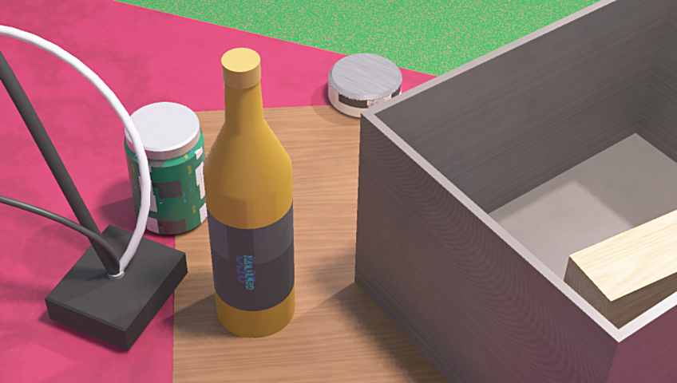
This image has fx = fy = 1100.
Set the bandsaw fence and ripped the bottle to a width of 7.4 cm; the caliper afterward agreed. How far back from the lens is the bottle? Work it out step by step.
Physical span = 7.4 cm (from the question)
Opposite edges: (205, 194), (292, 191)
Span in the image = √((292 − 205)² + (194 − 191)²) = 87 px
Distance from the camera = focal length × physical span / span in the image = 1100 × 7.4 / 87 = 93.6 cm
